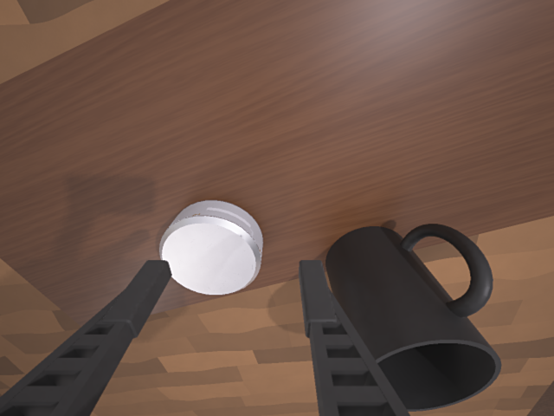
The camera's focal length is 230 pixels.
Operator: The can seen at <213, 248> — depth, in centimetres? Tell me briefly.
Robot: 18.2 centimeters, roughly.
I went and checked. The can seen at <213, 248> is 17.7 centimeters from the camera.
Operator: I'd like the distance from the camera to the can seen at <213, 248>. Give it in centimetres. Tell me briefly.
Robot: From what you told me, 17.7 centimeters.
